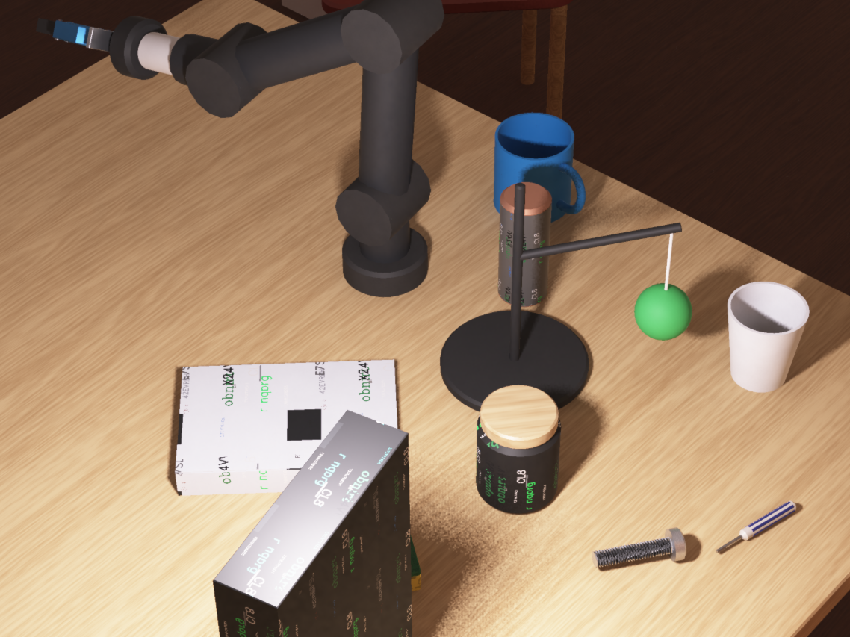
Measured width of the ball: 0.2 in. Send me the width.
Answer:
0.2 in can't be right. It looks like about 0.2 feet.
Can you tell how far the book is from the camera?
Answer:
Depth: 6.1 feet.
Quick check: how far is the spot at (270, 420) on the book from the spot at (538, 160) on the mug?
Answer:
That's roughly 1.4 feet.
